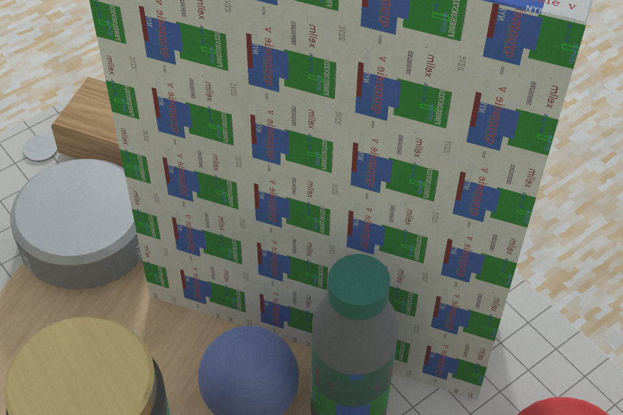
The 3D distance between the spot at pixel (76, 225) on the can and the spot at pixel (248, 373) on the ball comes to 16 centimetres.
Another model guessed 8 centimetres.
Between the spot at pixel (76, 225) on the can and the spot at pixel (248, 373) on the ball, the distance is 16 centimetres.
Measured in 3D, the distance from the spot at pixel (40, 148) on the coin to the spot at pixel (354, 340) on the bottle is 32 centimetres.
